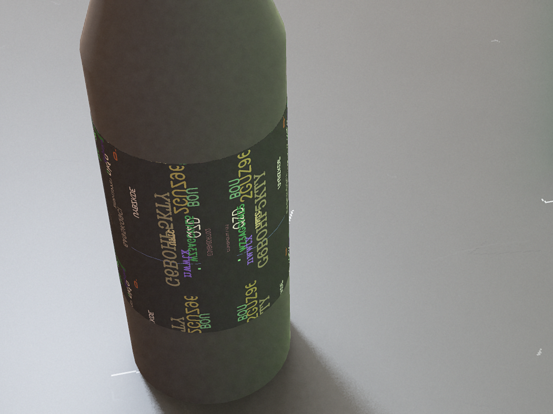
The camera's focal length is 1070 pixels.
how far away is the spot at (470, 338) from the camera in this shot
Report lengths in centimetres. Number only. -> 40.4
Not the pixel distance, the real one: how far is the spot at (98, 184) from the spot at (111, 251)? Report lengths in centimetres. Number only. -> 4.3
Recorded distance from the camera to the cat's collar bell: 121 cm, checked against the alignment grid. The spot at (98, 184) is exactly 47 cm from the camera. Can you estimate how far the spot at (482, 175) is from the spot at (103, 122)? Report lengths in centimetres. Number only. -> 21.5
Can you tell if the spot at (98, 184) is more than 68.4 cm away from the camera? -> no
